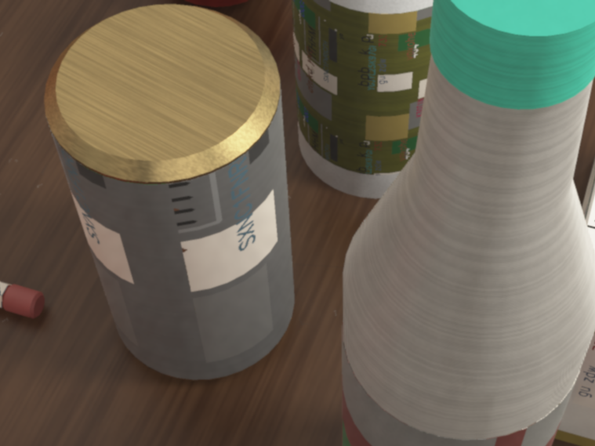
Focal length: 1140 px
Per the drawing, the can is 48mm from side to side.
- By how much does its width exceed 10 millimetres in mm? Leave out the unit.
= 38
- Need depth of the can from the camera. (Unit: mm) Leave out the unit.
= 229
